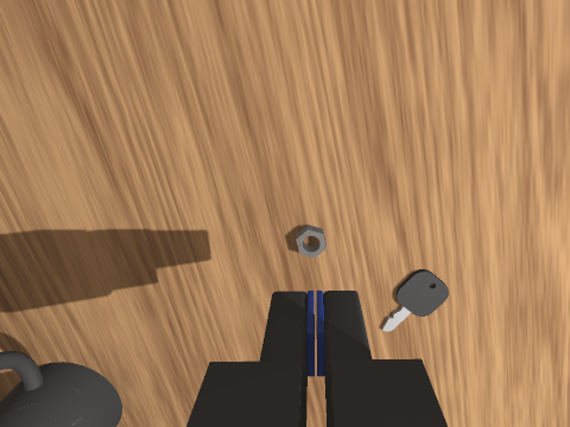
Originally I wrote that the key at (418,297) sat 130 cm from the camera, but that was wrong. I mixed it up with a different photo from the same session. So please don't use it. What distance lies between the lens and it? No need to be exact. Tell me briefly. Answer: About 23 cm from the camera.
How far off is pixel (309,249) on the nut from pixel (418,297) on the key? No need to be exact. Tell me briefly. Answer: Just about 8 cm.
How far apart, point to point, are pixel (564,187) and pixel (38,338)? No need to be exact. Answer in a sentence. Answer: My estimate is 34 cm.
